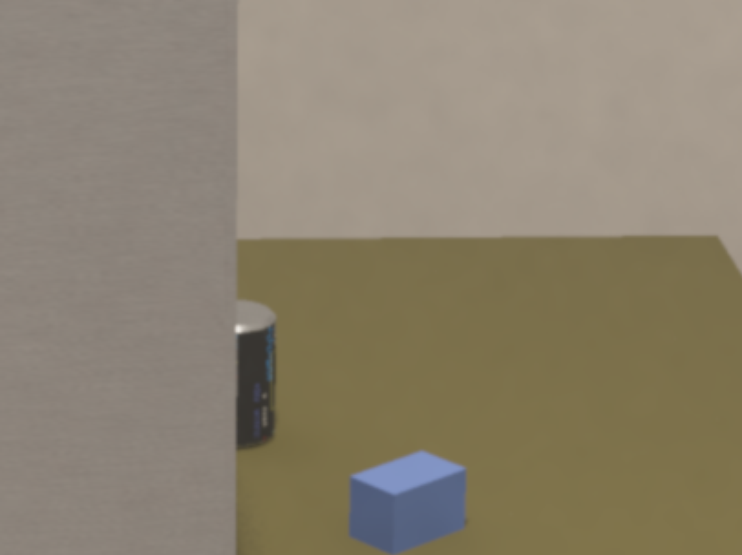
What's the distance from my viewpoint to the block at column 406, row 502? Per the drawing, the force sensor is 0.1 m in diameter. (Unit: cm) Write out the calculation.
Real size: about 6.6 cm
Endpoints: (393, 462), (422, 543)
Size in pixels = sqrt((422 - 393)^2 + (543 - 462)^2) = 86 px
Focal length: about 2860 px
Depth = focal length * real size / size in pixels = 2860 * 6.6 / 86 = 219.5 cm
